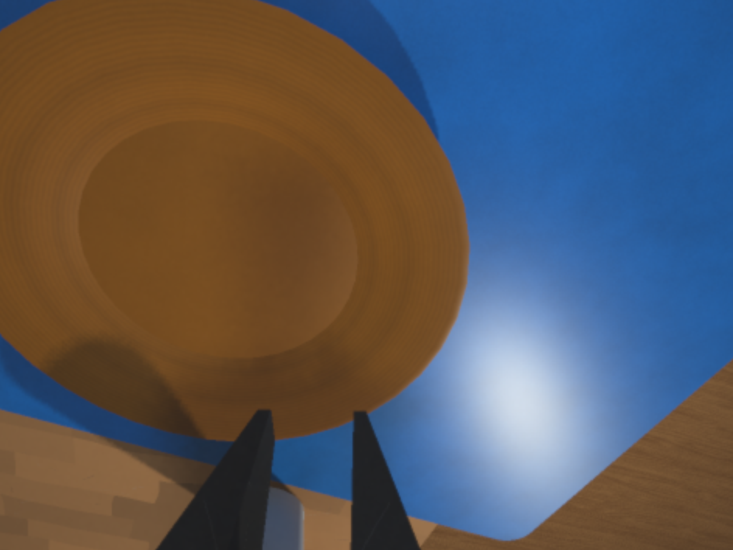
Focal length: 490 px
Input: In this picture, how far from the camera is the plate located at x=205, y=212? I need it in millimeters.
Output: roughly 194 millimetres
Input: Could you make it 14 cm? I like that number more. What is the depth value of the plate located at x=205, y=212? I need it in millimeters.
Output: roughly 194 millimetres
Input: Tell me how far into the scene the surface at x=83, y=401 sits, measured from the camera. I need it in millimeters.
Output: roughly 261 millimetres
